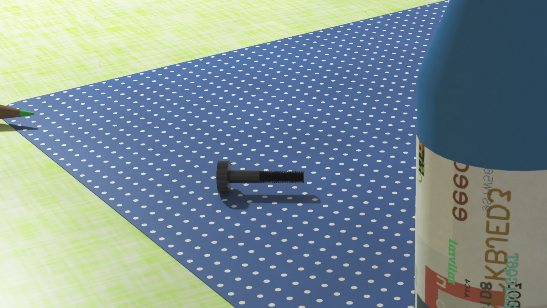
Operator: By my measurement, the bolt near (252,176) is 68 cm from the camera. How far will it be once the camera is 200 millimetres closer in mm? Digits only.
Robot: 480
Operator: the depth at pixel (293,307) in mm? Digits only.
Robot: 564
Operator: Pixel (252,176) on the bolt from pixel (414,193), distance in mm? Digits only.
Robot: 96
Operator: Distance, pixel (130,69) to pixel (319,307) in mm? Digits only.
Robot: 392
